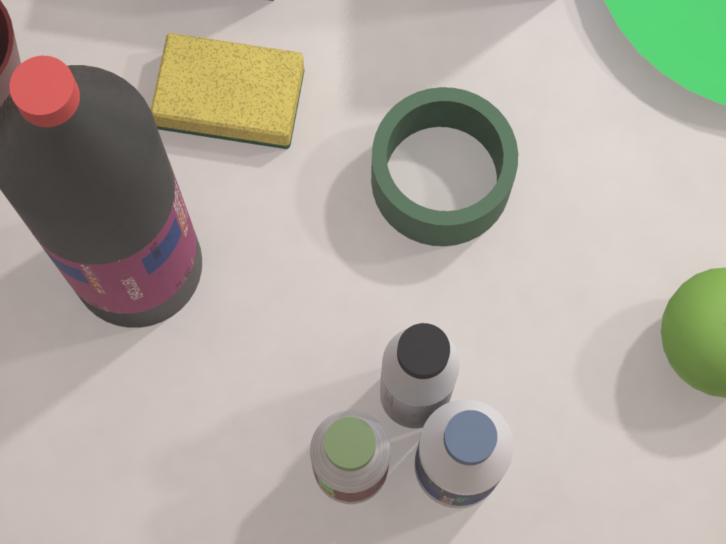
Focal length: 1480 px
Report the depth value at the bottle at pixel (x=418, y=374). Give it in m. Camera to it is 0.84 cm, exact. That 0.84 cm doesn't fit this picture. I'd estimate 0.837 m.
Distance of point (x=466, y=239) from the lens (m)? Roughly 0.99 m.
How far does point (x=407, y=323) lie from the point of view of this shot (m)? Roughly 0.983 m.
